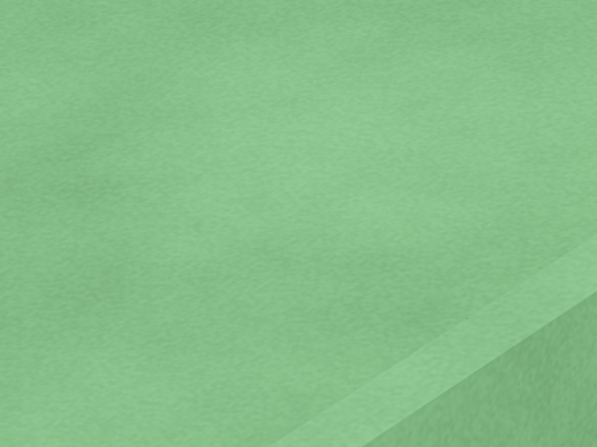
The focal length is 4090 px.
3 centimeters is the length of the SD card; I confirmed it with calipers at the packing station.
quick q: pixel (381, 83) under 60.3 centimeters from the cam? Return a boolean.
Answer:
true
